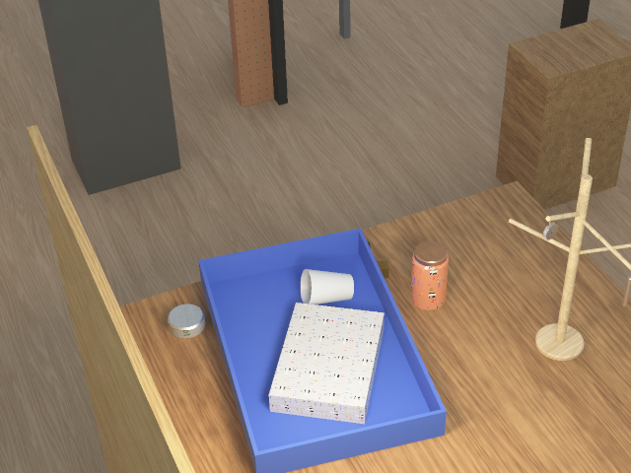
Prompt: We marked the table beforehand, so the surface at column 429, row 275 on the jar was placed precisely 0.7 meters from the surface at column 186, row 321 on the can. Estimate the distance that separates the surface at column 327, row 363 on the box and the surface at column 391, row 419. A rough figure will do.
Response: I get 0.2 meters.

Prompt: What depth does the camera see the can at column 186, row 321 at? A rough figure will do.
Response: That's 3.2 meters.

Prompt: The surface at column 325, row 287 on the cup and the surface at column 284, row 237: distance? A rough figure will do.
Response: It comes to 1.8 meters.

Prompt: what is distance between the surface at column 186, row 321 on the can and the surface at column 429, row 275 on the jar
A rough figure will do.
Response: According to the information above, 0.7 meters.

